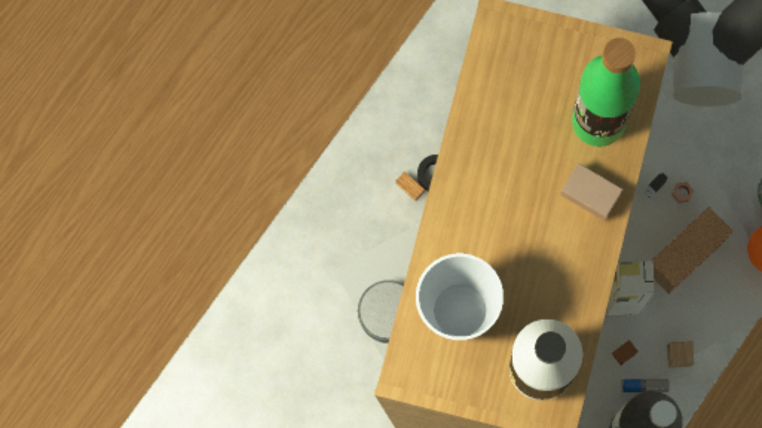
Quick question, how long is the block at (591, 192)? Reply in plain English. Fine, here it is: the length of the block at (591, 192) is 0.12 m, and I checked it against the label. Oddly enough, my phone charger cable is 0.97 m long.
The overall length of the block at (591, 192) works out to 0.12 m.
